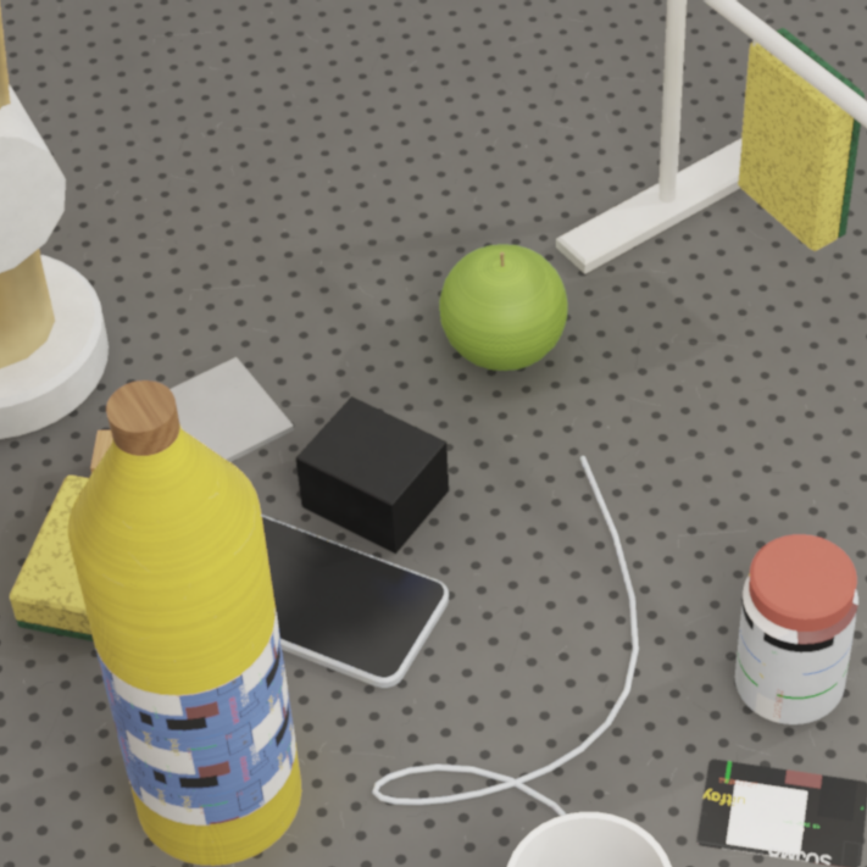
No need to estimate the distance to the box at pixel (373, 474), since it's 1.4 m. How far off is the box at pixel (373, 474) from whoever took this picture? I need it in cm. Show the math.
Distance from the camera = 140.0 cm (as stated)
So the depth is 140.0 cm.
